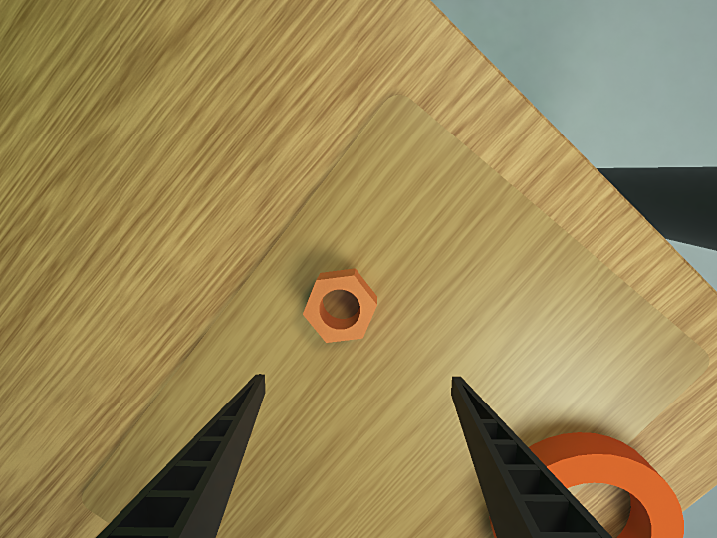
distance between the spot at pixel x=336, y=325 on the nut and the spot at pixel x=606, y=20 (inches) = 46.4
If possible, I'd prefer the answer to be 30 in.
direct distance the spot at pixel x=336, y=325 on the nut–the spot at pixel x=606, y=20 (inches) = 46.4
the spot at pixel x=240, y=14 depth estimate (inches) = 10.4
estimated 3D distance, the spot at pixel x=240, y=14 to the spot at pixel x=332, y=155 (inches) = 3.7
